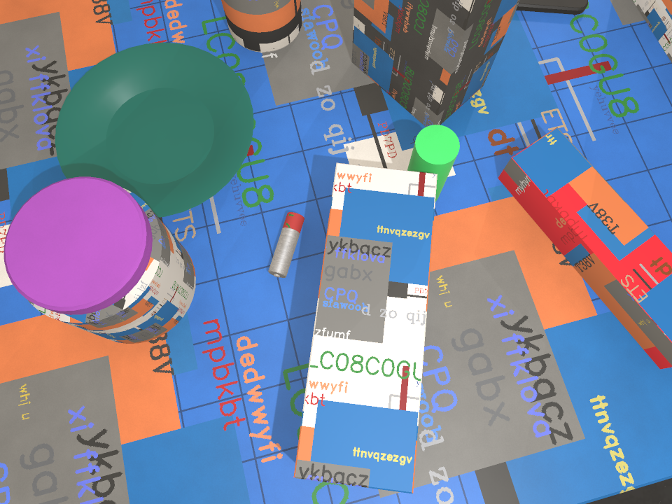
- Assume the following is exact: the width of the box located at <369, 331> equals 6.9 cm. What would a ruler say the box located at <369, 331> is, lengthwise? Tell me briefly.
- 20.2 cm end to end.
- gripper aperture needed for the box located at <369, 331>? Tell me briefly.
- According to the information above, 6.9 cm.
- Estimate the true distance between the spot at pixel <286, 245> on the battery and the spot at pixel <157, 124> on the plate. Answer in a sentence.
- It comes to 15.8 cm.
